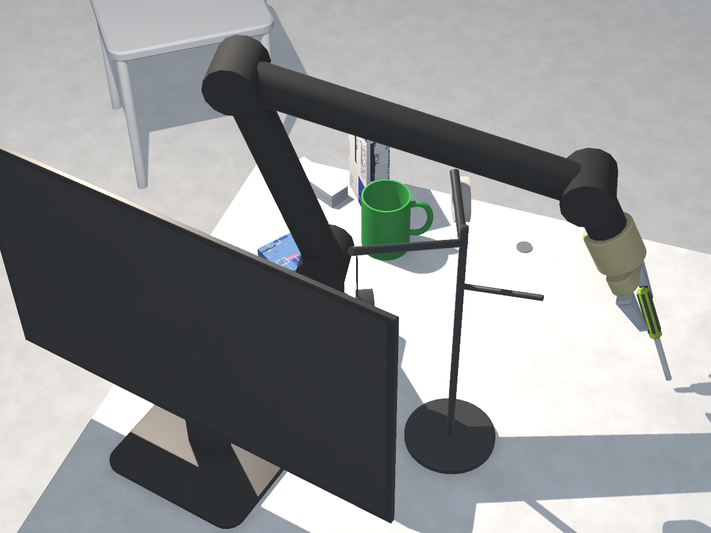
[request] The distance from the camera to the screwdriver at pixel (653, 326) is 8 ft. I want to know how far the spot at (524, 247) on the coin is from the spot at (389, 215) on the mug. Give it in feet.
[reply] 1.1 ft
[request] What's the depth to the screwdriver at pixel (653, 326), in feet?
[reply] 8 ft
